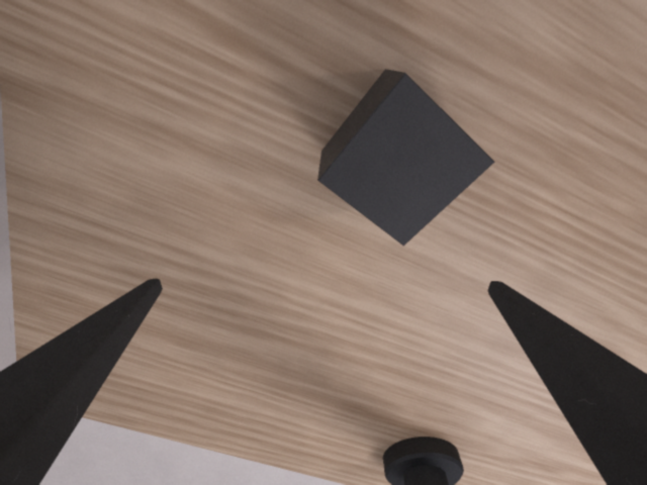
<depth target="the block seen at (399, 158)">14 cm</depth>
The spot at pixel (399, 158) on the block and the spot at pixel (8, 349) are 37.2 cm apart.
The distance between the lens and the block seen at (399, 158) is 14 cm.
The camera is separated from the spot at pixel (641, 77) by 17.1 cm.
